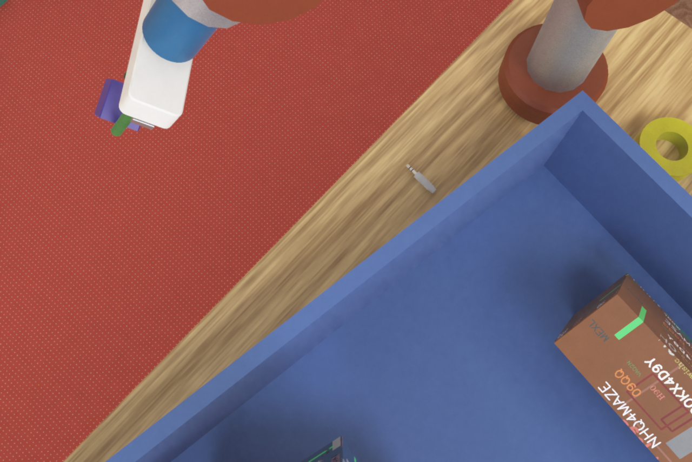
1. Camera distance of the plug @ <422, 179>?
I'd say 65cm.
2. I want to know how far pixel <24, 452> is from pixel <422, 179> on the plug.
They're about 127cm apart.
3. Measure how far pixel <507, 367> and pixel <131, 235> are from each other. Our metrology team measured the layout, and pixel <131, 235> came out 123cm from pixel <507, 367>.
123cm
